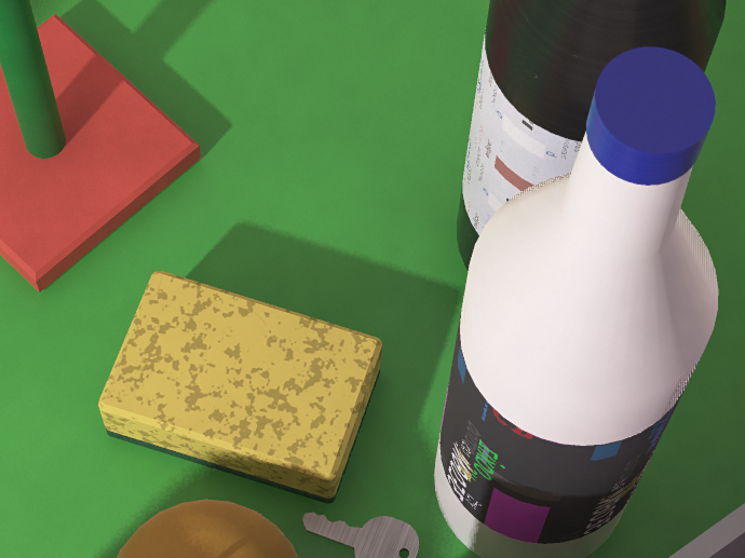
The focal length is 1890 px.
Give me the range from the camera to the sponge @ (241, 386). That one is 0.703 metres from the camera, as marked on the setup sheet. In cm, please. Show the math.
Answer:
Distance = 70.3 cm (as stated)
Answer: 70.3 cm
